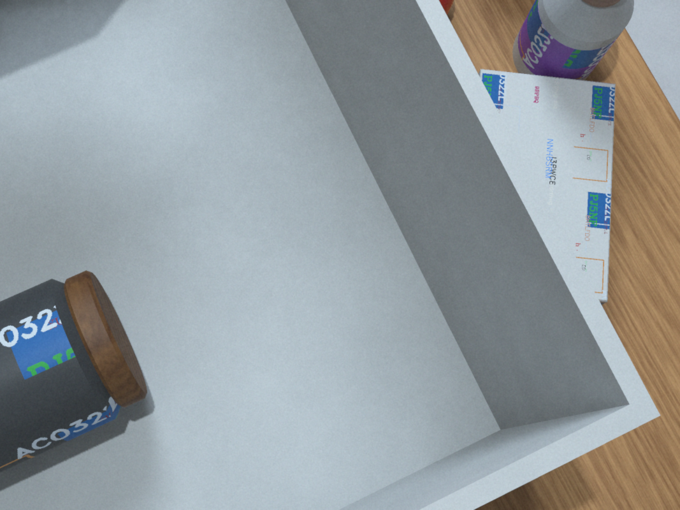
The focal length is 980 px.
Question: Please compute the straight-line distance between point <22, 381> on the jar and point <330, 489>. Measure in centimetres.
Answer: 18.1 cm

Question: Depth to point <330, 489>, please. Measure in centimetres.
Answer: 55.2 cm

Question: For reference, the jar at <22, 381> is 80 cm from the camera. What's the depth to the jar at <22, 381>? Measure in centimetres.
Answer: 80 cm

